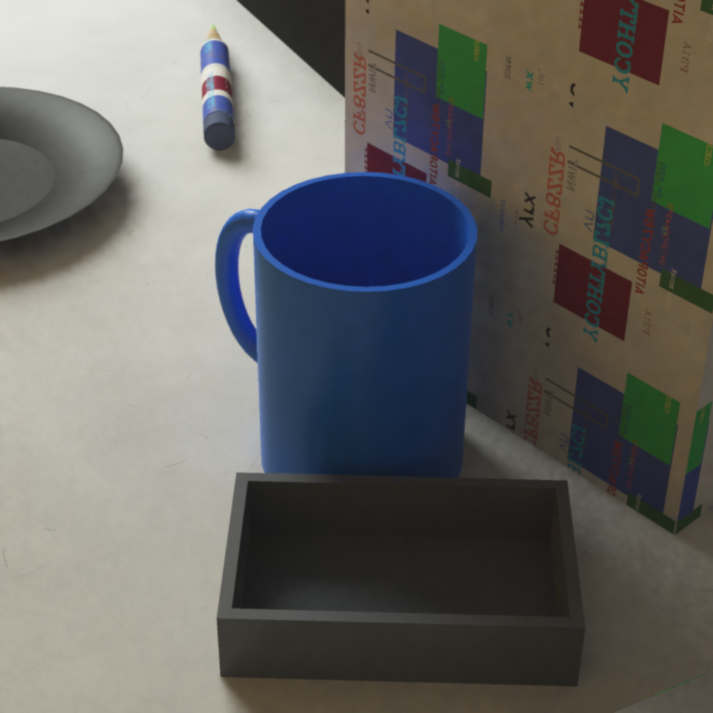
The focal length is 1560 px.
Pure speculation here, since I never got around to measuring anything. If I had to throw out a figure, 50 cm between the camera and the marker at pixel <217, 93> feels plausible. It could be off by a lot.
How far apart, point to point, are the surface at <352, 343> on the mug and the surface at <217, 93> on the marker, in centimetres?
34.8
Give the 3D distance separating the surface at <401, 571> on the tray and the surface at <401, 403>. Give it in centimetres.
6.4
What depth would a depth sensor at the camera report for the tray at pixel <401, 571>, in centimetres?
59.2
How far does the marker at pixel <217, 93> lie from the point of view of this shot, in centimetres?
87.4
